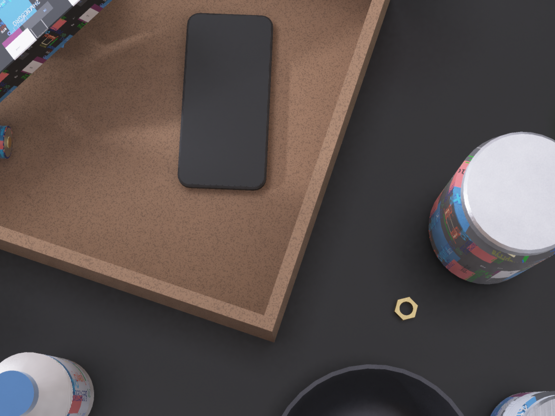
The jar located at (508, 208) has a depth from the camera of 658 mm.
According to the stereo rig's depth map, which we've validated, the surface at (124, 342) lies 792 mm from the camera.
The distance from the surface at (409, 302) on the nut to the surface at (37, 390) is 290 mm.
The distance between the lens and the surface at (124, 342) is 792 mm.
